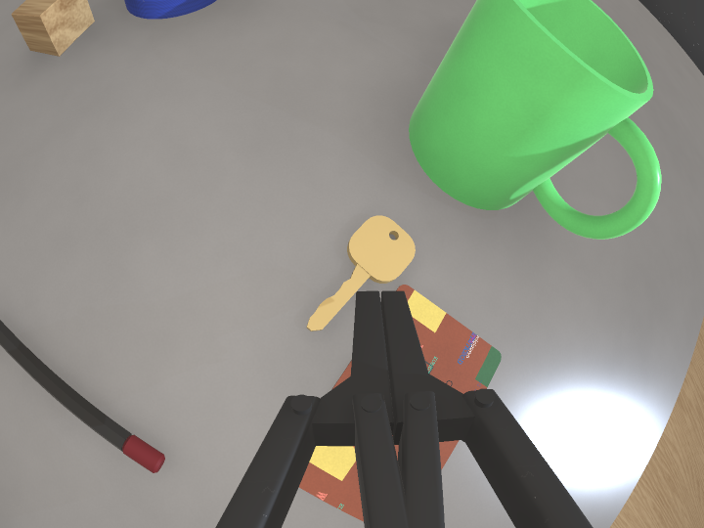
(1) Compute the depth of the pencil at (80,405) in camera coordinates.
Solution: Approx. 3.8 in.
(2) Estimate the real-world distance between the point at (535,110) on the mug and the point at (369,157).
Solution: Approx. 3 in.
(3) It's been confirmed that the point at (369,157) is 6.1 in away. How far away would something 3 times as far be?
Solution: 18.3 in.
